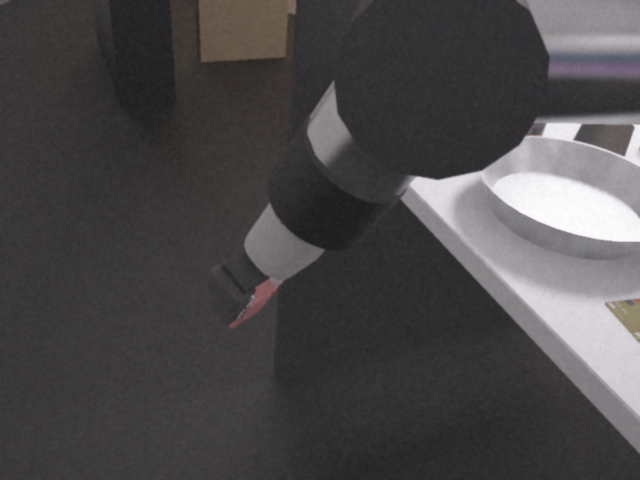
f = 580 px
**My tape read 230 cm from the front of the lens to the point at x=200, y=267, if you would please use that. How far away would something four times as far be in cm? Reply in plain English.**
That would be 920cm.

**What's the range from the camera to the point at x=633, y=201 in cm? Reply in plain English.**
95cm.

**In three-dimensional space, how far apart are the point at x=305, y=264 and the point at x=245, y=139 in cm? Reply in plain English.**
Straight line: 280.6cm.

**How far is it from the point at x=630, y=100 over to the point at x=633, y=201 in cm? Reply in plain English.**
72.9cm

